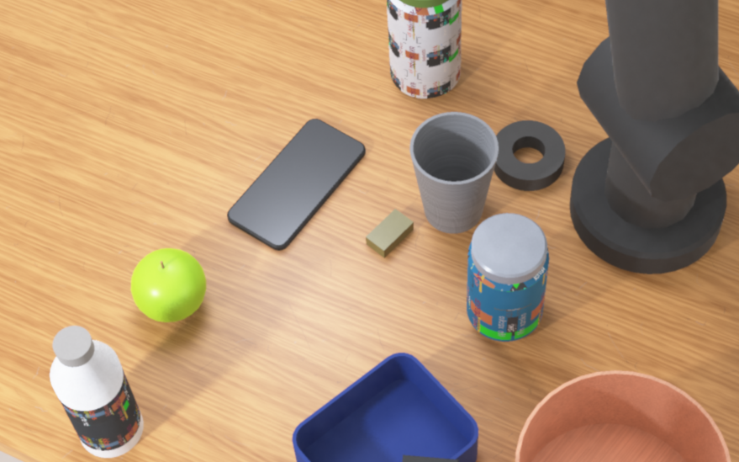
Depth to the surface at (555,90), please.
About 1.447 metres.

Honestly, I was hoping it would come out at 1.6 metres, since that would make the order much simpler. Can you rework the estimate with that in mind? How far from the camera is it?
About 1.447 metres.

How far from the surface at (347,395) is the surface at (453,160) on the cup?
About 0.261 metres.

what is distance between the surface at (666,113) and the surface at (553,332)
About 0.247 metres.

